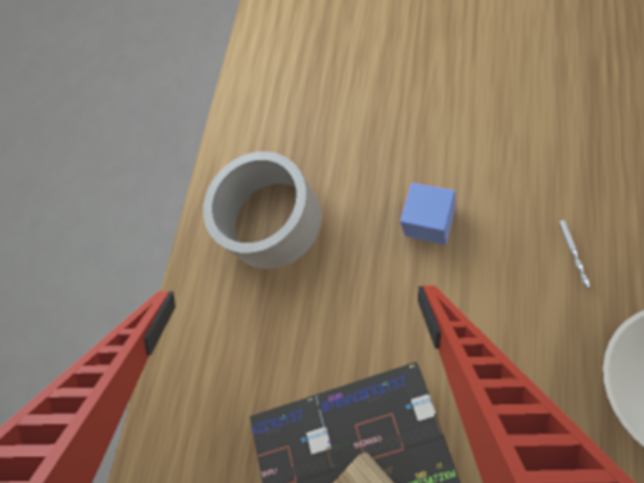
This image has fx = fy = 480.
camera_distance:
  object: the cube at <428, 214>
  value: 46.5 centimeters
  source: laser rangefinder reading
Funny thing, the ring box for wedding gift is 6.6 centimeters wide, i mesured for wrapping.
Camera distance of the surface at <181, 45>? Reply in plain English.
It's 192.5 centimeters away.
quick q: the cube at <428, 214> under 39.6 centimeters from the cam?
no
